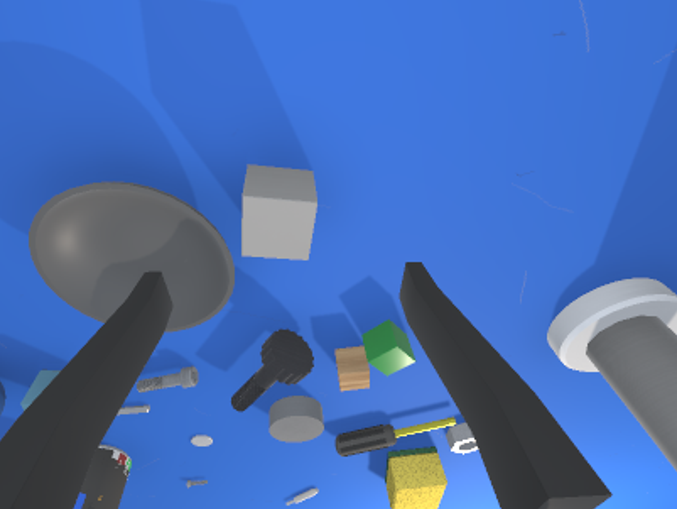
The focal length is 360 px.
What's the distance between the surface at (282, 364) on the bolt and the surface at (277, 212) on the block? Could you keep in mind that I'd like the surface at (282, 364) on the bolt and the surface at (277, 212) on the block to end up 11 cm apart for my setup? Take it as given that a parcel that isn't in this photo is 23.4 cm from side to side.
12 cm.
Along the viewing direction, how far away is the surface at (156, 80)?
15.6 cm.
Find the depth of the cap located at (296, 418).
31.2 cm.
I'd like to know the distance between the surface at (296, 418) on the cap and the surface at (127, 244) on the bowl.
20.6 cm.
